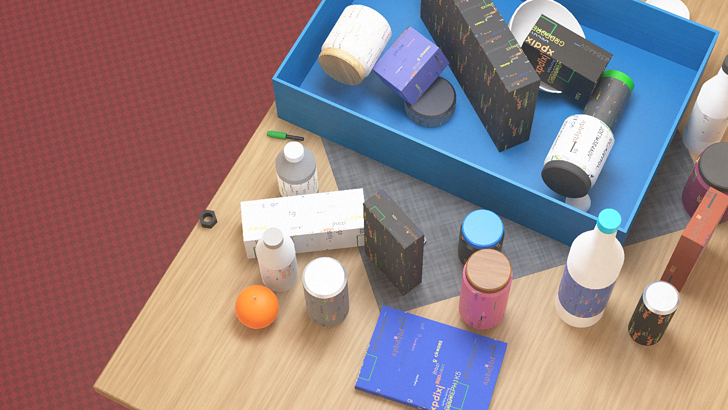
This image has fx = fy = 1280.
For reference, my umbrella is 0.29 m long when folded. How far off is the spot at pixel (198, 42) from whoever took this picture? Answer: 3.05 m
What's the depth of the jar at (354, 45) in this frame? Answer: 2.01 m
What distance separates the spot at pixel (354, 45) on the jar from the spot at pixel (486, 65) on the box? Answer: 0.21 m
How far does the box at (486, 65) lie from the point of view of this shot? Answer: 1.97 m
